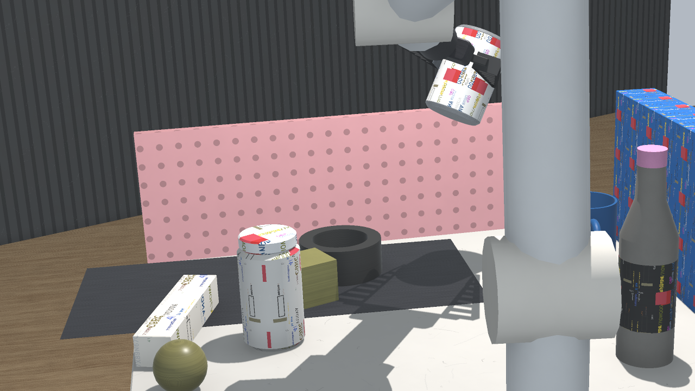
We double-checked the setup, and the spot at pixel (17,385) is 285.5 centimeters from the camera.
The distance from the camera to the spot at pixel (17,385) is 285.5 centimeters.
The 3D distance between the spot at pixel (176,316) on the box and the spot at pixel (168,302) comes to 4.3 centimeters.
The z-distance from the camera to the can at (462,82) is 119 centimeters.
